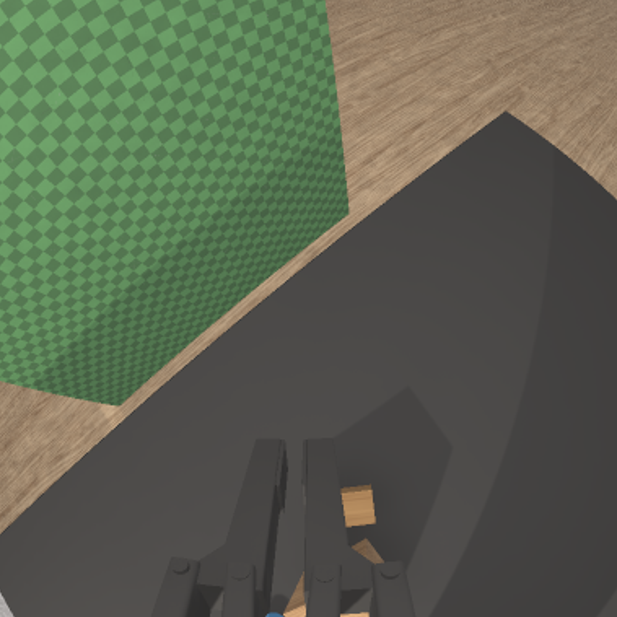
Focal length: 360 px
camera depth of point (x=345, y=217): 1025 mm
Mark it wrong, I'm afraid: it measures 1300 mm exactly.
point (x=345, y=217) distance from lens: 1300 mm
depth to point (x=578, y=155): 1249 mm
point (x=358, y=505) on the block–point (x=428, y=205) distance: 324 mm
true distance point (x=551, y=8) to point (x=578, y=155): 2085 mm
